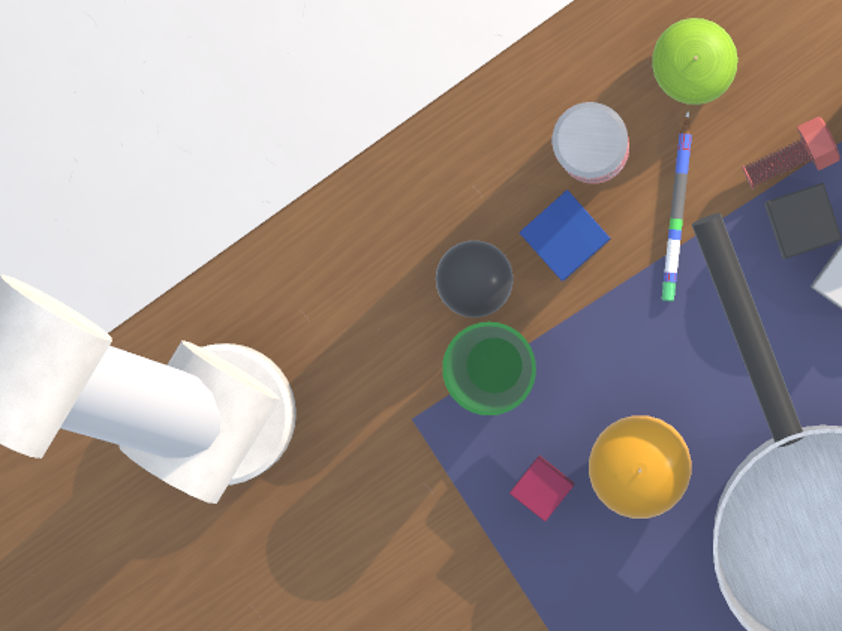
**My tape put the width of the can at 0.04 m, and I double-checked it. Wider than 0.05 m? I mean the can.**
No

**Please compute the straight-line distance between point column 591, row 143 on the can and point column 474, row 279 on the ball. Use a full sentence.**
Measured point to point, point column 591, row 143 on the can and point column 474, row 279 on the ball are 0.11 m apart.

